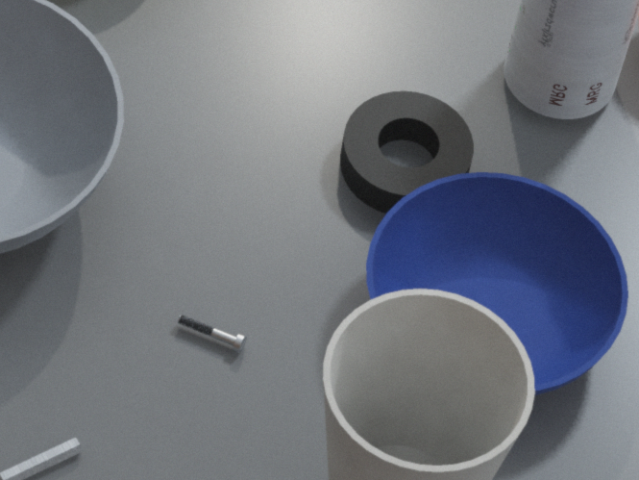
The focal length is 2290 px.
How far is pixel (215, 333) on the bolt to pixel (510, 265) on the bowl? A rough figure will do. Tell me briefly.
~16 centimetres

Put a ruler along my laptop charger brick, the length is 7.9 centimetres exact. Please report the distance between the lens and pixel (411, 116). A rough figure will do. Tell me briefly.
Depth: 119 centimetres.

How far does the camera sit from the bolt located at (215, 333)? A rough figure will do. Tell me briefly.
Roughly 112 centimetres.

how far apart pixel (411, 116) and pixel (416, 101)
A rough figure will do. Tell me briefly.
About 1 centimetre, straight-line.

